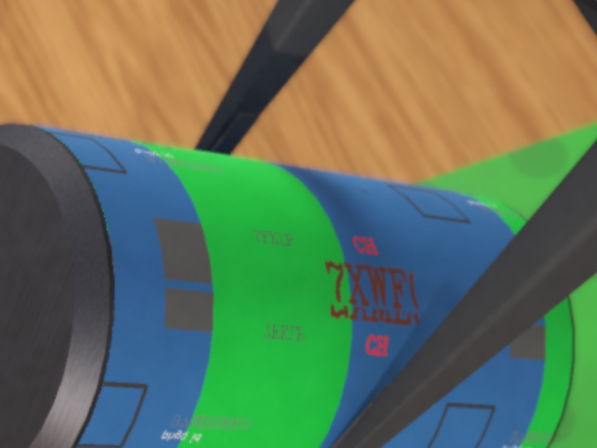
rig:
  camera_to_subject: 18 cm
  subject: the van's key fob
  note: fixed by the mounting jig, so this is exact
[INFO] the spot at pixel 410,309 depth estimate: 39 cm
